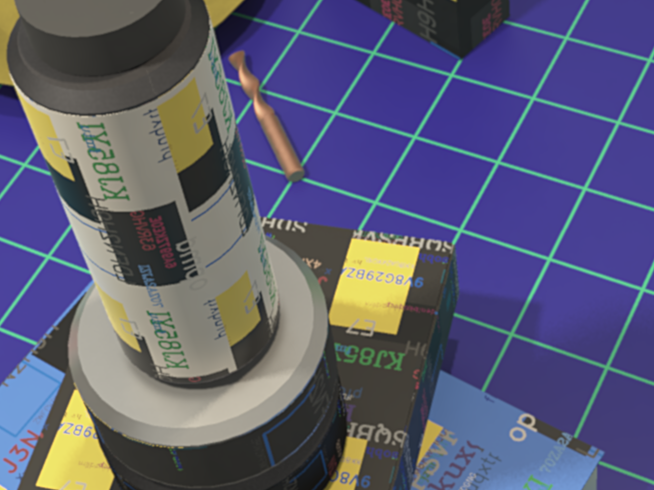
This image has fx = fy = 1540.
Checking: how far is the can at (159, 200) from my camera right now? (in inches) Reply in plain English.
Looks like 16 inches.
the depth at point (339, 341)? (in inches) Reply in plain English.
Somewhere near 22.4 inches.
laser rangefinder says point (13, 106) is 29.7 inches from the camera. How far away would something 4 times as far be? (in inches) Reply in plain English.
Going by the figure you gave, it's 118.8 inches.
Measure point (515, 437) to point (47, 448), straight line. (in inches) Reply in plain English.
It comes to 6.8 inches.
